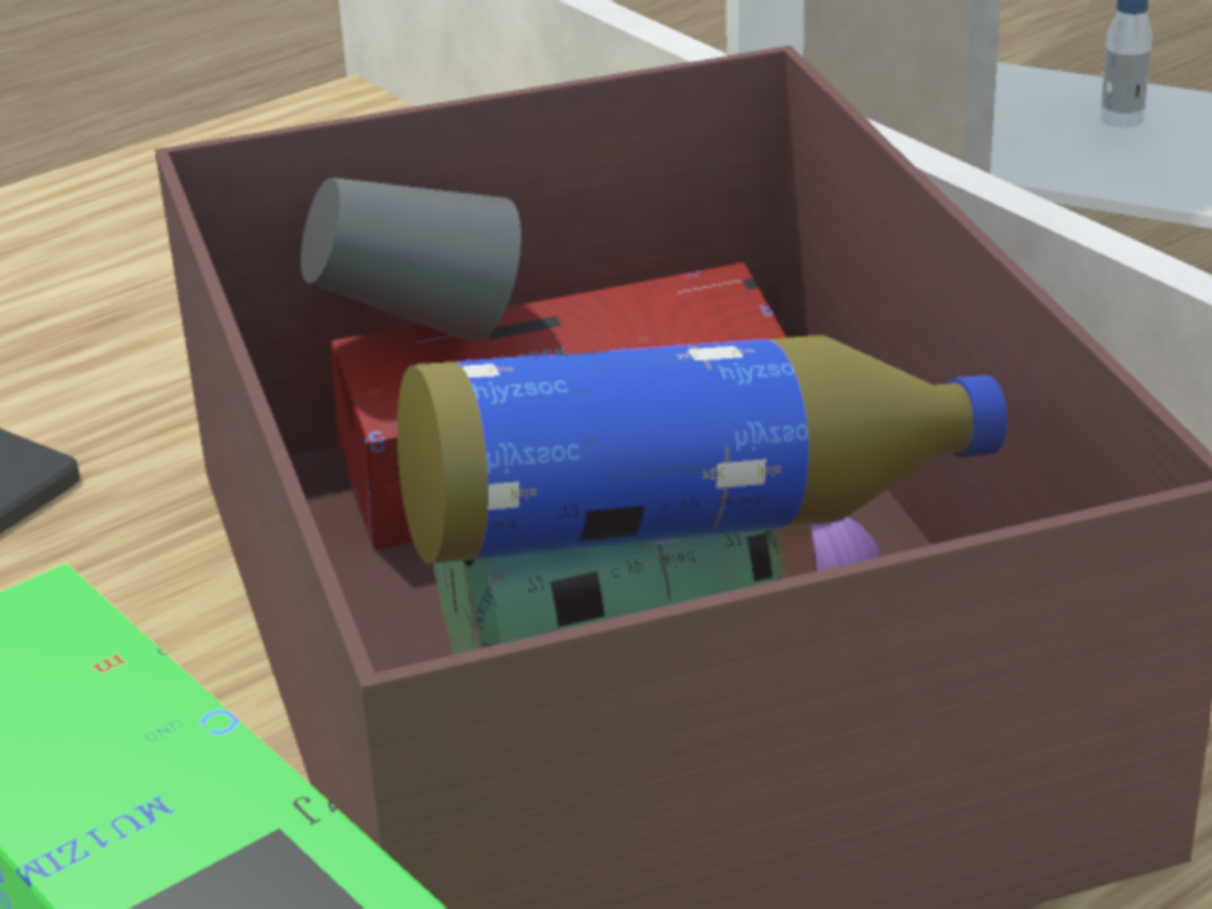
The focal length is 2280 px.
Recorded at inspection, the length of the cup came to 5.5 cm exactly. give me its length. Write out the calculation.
Actual size: about 5.5 cm (from the question)
There's nothing to calculate: the length is 5.5 cm.
